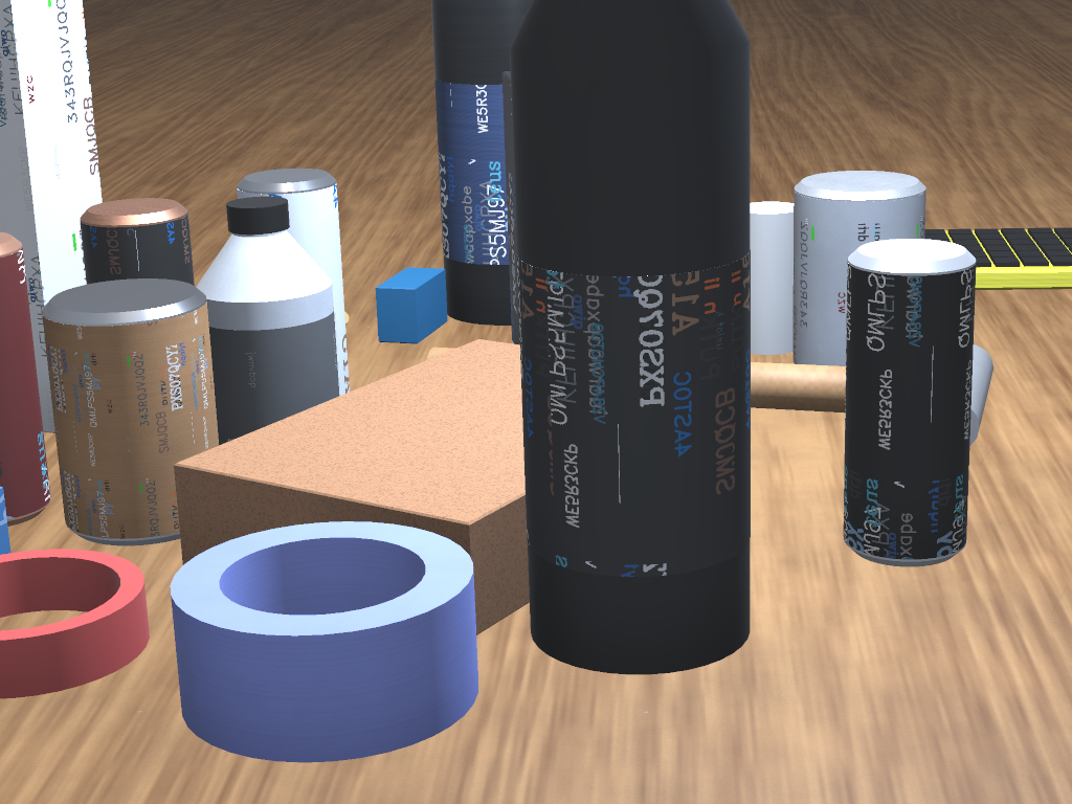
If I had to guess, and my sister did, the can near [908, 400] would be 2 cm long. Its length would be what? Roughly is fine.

14 cm

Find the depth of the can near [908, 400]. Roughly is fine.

80 cm

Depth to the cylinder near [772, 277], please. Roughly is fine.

114 cm

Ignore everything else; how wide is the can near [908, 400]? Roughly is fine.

5 cm

